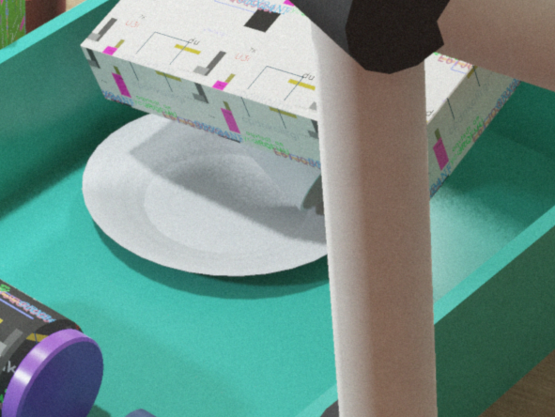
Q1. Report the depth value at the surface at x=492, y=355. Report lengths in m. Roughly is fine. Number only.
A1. 1.52

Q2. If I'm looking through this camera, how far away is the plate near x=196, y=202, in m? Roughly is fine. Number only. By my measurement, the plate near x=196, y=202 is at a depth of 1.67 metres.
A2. 1.67

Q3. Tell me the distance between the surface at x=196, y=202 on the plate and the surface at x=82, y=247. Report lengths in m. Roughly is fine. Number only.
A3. 0.09

